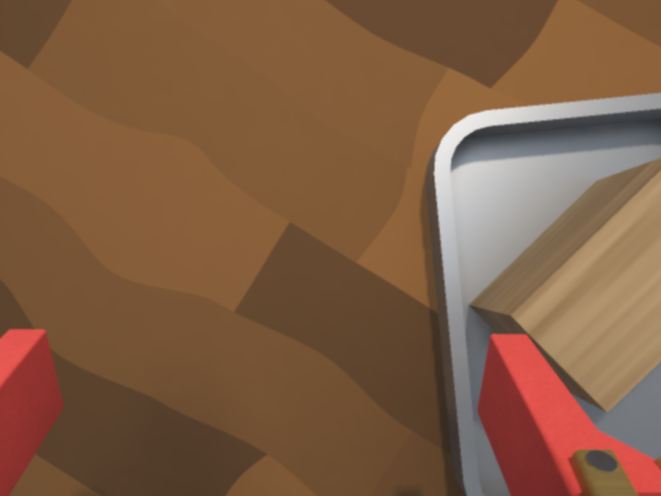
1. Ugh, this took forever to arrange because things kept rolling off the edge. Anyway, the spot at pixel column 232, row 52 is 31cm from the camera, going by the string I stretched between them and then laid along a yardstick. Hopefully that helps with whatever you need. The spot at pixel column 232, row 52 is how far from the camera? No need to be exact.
31cm
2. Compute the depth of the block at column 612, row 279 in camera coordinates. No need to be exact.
About 23cm
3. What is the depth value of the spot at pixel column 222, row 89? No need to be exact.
About 31cm
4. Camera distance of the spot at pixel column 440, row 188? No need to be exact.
About 28cm
